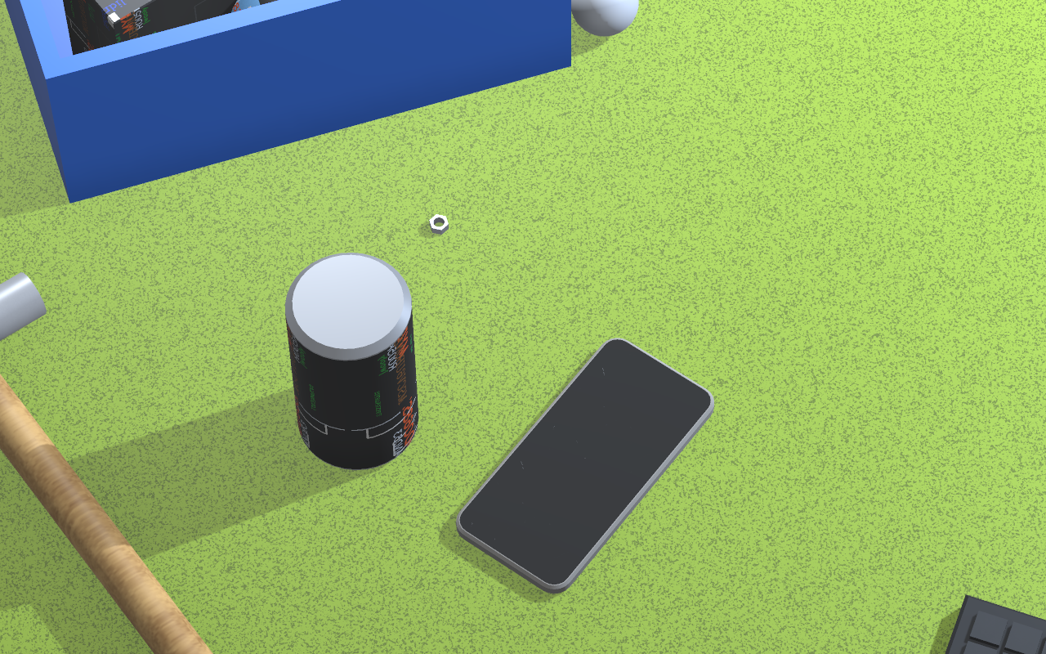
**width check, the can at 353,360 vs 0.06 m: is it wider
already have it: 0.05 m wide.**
Nope

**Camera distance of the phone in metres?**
1.57 m

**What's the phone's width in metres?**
0.06 m

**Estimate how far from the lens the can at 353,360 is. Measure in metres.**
1.5 m

